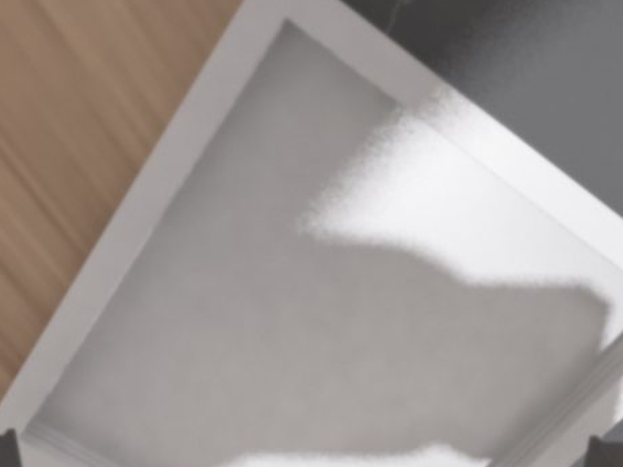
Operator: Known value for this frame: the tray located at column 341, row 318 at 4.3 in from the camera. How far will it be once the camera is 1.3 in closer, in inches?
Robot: 3
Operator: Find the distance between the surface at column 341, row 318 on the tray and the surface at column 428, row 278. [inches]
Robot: 0.7
